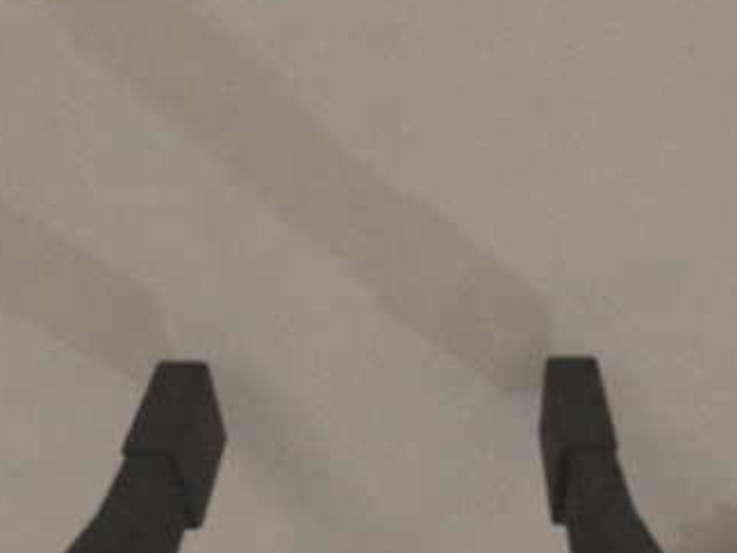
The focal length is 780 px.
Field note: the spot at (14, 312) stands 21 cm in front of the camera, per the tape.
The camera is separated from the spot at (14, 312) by 21 cm.
